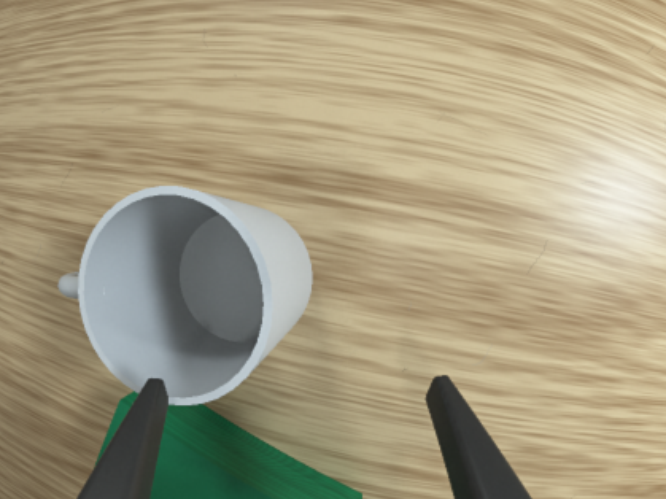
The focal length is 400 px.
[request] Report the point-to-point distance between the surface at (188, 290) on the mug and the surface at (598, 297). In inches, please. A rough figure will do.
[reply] Roughly 9 in
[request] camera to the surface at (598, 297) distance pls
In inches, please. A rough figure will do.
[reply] Roughly 8 in
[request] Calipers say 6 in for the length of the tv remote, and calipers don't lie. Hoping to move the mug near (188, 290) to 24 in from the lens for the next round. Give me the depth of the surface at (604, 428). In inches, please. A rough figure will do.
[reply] Roughly 8 in
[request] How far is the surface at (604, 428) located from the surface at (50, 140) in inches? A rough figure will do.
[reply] Roughly 16 in
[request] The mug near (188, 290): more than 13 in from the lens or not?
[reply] No
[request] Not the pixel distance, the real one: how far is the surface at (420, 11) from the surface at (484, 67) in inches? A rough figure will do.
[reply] Roughly 2 in
